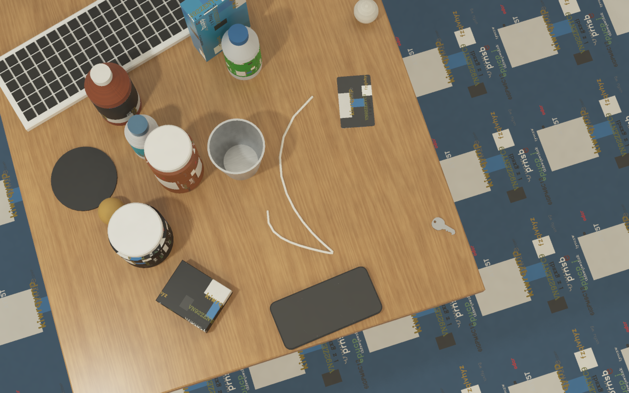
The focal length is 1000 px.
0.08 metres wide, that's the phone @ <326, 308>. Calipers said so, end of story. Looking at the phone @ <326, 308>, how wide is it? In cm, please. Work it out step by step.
Real size ≈ 8.0 cm (your figure)
There's nothing to calculate: the width is 8.0 cm.
